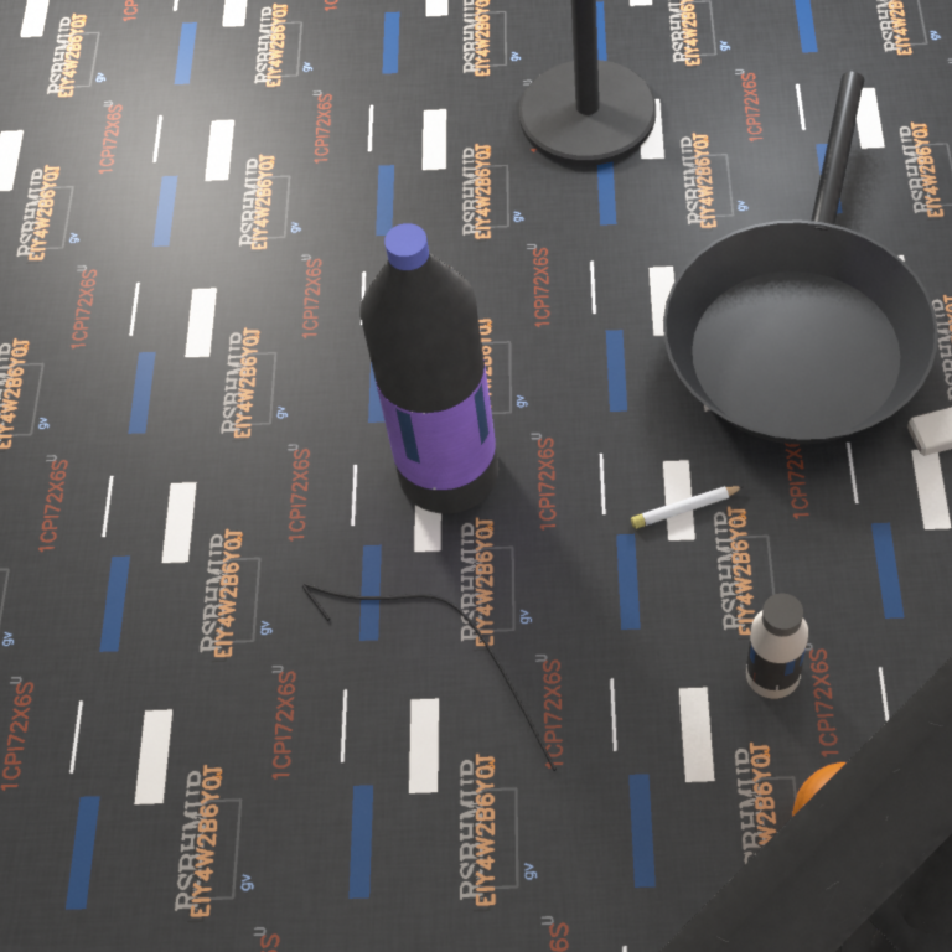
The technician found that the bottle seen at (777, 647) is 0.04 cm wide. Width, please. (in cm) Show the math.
0.04 cm can't be right, so I'll go by the picture.
Depth ≈ 125.5 cm
Opposite edges: (750, 641), (804, 649)
Apparent span = √((804 - 750)² + (649 - 641)²) = 55 px
Focal length ≈ 1660 px
Real span = depth × apparent span / focal length = 125.5 × 55 / 1660 = 4.2 cm
